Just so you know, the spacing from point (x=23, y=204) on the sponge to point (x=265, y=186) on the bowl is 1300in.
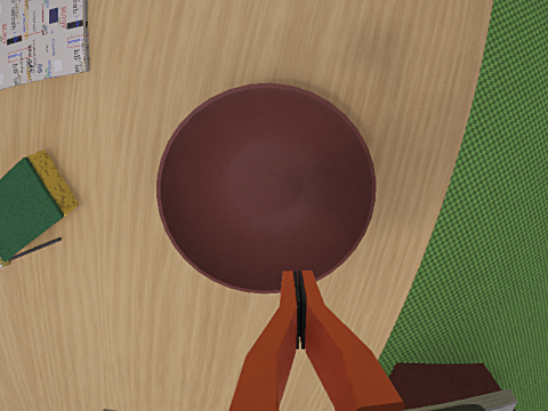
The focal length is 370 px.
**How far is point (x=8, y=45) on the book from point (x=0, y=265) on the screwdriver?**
8.9in

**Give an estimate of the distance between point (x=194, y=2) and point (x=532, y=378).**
85.5in

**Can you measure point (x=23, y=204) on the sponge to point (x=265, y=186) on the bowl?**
It looks closer to 8.5in, so I'd double-check that 1300in.

